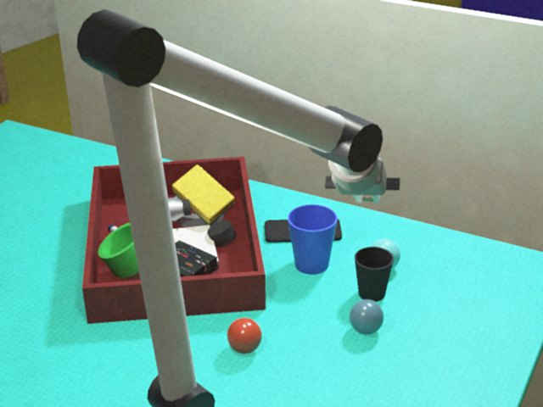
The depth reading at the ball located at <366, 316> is 1518 mm.
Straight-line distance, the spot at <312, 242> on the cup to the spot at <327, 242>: 28 mm.
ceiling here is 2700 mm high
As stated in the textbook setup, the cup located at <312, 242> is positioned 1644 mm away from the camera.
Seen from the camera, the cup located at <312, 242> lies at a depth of 1644 mm.
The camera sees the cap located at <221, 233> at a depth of 1736 mm.
